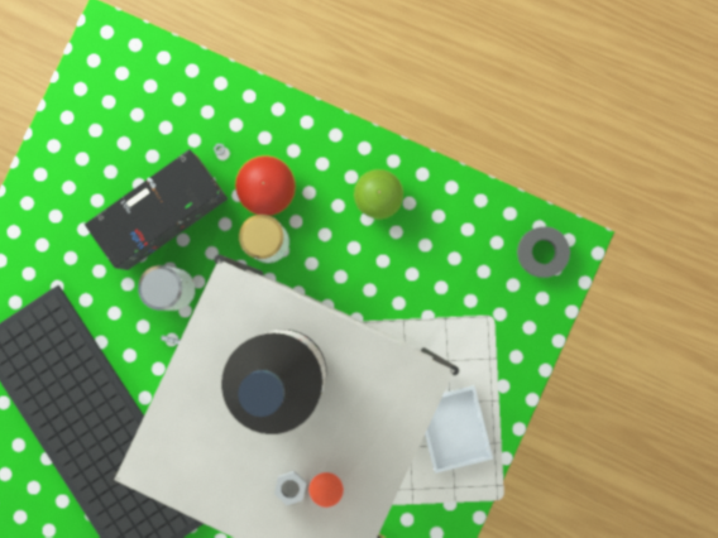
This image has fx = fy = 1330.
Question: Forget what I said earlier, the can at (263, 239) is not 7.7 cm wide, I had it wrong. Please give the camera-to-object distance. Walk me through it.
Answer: Physical size ≈ 5.9 cm
Opposite edges: (246, 221), (281, 256)
Size in pixels = √((281 − 246)² + (256 − 221)²) = 49 px
Distance = focal length × physical size ÷ size in pixels = 1330 × 5.9 ÷ 49 = 160.1 cm
